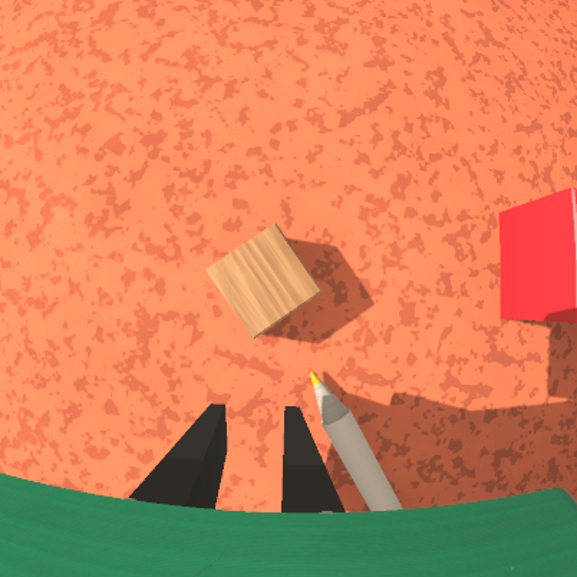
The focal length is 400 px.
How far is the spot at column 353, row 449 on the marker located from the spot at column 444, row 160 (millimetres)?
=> 148
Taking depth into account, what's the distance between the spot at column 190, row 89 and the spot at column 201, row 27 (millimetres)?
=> 40
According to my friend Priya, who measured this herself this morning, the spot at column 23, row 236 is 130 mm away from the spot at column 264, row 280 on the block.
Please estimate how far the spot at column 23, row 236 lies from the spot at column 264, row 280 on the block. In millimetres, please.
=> 130
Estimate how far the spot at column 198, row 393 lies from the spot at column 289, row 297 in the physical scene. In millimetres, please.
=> 67
